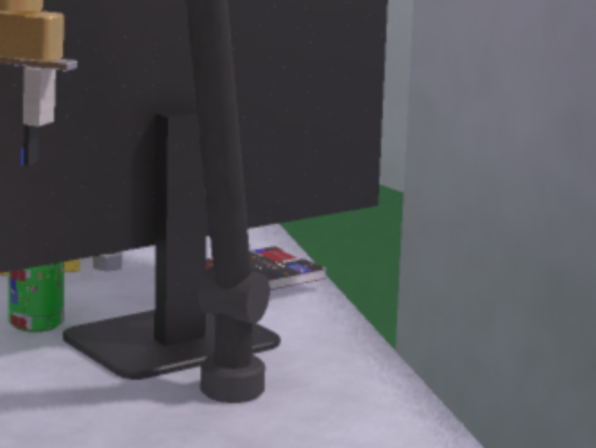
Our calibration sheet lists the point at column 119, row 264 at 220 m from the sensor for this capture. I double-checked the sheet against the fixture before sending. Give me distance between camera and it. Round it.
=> It looks closer to 216 centimetres, so I'd double-check that 220 m.
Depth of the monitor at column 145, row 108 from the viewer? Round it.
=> ~180 centimetres.
